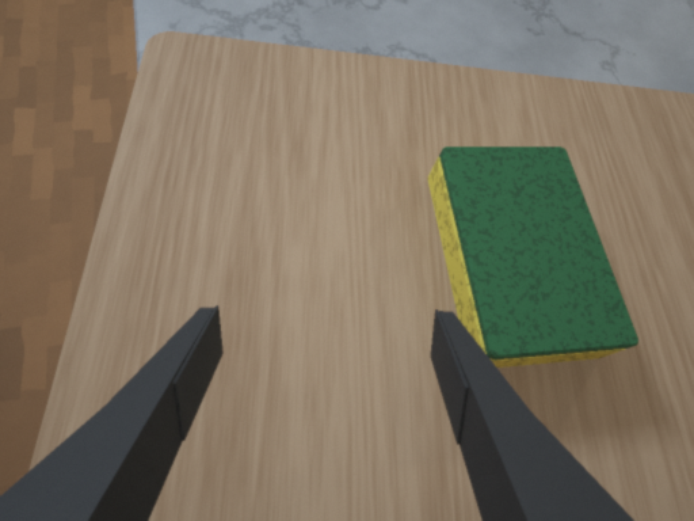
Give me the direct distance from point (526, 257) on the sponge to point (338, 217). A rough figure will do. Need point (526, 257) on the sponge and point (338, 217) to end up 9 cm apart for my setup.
10 cm
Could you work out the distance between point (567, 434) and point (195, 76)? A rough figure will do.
28 cm
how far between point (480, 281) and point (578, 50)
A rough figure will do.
23 cm
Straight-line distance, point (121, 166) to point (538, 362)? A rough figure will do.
23 cm
